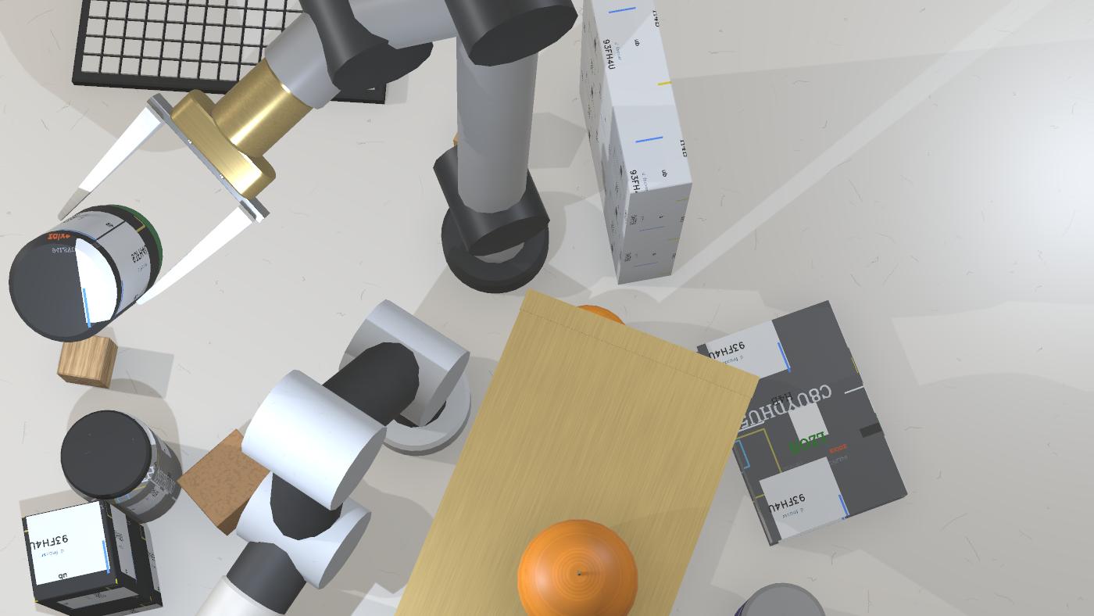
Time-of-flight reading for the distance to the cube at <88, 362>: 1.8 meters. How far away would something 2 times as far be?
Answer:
3.6 meters
